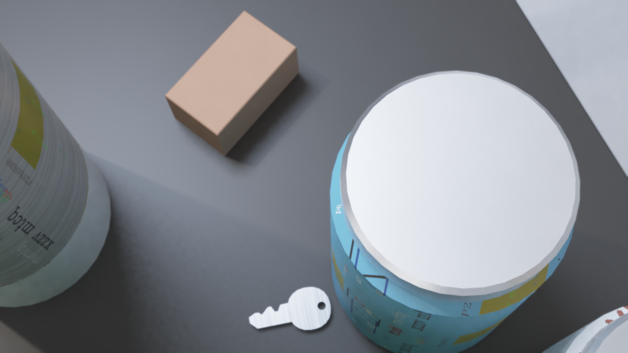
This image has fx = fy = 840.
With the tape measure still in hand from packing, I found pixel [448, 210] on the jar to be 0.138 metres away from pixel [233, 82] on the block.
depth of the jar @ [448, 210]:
0.228 metres
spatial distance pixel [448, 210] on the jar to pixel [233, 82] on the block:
0.138 metres
